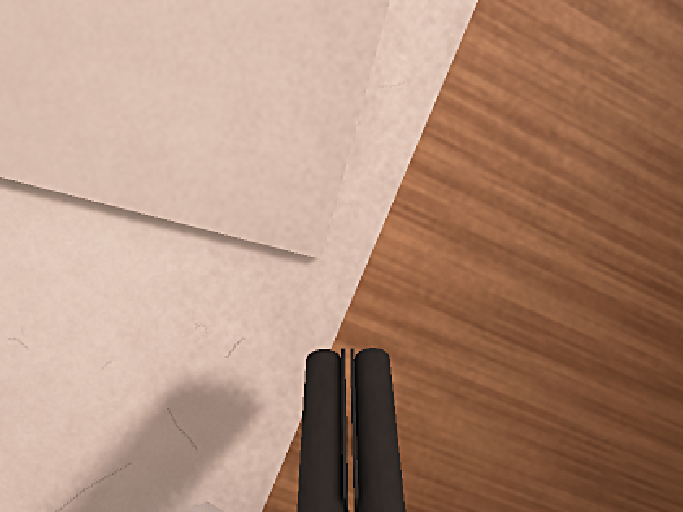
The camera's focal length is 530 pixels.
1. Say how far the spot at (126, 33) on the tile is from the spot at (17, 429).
0.09m
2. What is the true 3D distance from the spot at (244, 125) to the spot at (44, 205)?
0.047m
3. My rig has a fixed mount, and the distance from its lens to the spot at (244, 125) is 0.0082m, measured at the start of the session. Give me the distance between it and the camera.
That 0.0082m doesn't fit this picture. I'd estimate 0.119m.
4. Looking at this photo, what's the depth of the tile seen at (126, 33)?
0.114m
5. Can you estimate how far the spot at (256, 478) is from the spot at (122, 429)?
0.033m
